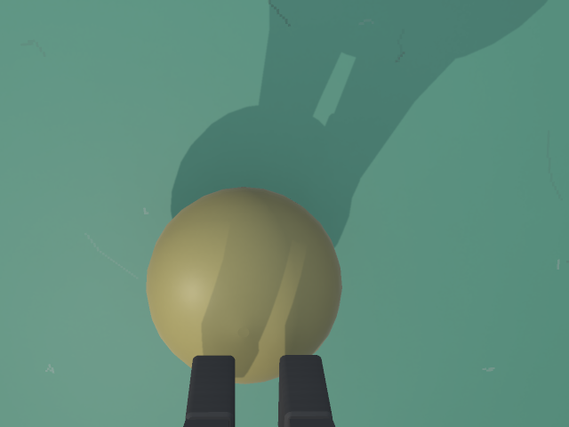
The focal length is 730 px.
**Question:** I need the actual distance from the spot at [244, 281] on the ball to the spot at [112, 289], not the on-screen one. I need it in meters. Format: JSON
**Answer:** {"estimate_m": 0.053}

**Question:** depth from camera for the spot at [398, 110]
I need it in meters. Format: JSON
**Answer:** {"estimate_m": 0.16}

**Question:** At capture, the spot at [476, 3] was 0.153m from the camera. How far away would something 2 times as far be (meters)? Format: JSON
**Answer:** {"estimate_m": 0.306}

